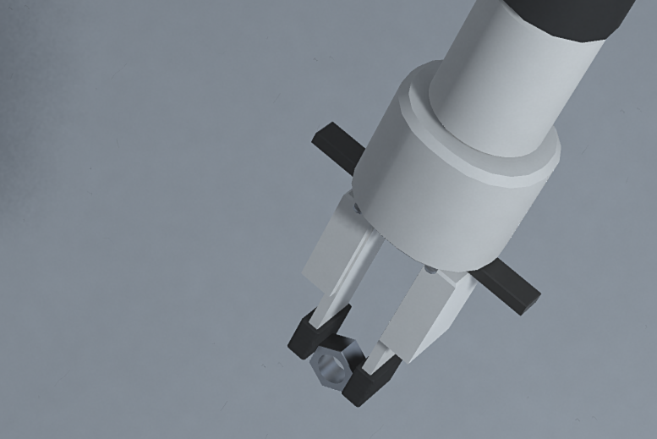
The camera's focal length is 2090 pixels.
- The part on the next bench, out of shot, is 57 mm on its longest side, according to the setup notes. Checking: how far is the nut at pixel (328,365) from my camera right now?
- approximately 838 mm
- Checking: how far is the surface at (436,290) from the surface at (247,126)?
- approximately 439 mm
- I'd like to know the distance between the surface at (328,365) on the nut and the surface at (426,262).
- approximately 106 mm
